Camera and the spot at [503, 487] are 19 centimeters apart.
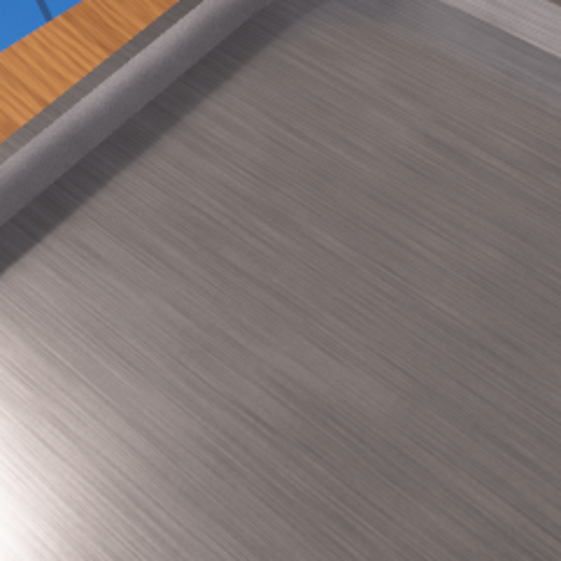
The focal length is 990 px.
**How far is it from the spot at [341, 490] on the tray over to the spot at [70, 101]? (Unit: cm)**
11.6

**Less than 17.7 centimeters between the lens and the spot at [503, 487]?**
no

